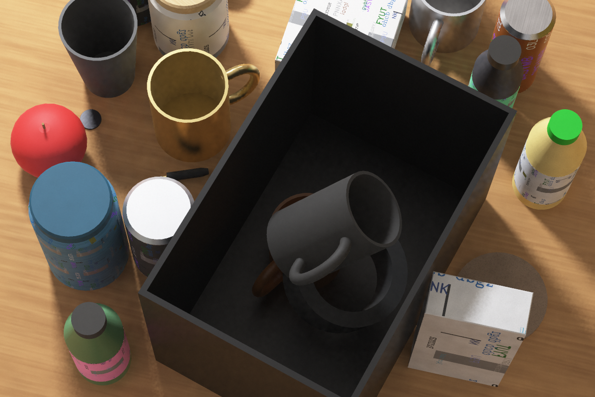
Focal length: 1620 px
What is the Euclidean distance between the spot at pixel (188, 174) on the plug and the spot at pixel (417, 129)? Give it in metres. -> It comes to 0.24 metres.
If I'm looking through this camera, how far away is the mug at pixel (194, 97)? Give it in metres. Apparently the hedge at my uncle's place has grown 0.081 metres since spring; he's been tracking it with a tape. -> 1.63 metres from the camera.
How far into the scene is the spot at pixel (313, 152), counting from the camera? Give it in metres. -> The depth is 1.61 metres.
